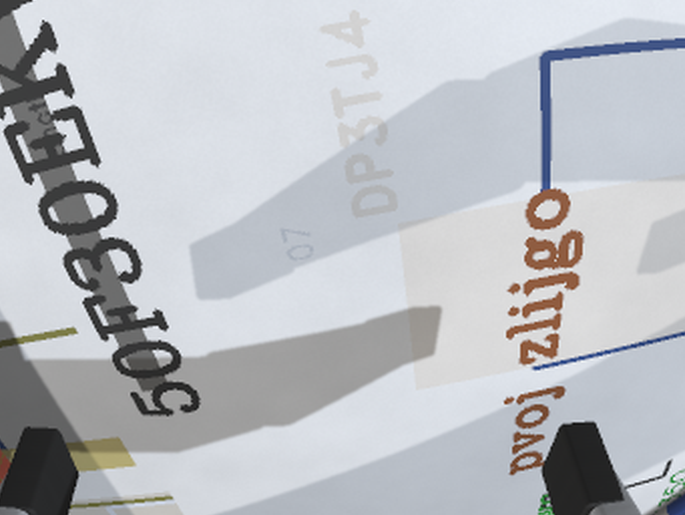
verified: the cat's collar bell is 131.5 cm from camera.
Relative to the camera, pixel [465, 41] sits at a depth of 13 cm.
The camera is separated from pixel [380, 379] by 18.6 cm.
